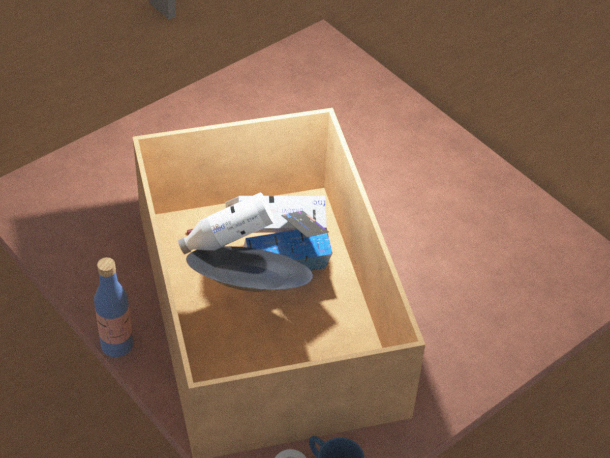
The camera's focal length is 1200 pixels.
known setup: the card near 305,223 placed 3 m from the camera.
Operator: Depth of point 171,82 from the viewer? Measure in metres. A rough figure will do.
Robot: 5.2 m
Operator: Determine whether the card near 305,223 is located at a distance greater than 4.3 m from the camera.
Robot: no
